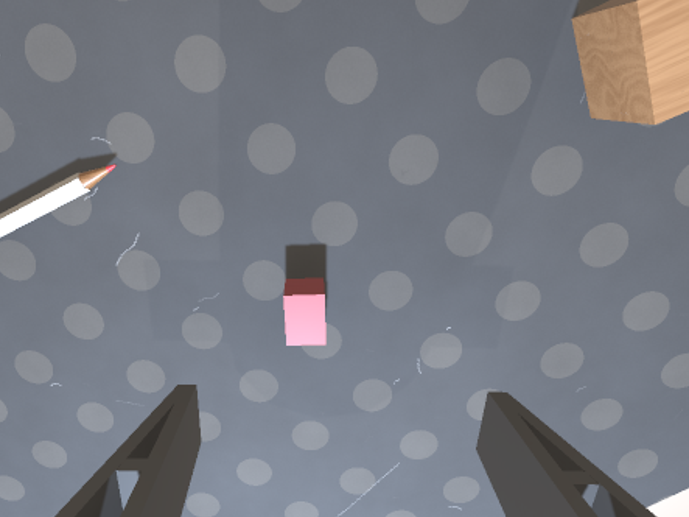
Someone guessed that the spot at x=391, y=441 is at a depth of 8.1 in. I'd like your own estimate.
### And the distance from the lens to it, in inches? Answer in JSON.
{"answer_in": 10}

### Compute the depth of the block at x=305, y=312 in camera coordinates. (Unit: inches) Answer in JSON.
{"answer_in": 8}

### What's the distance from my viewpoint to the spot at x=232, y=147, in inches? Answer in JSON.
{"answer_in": 7.8}

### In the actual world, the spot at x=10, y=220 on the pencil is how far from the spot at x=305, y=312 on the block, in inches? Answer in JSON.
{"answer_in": 5.4}

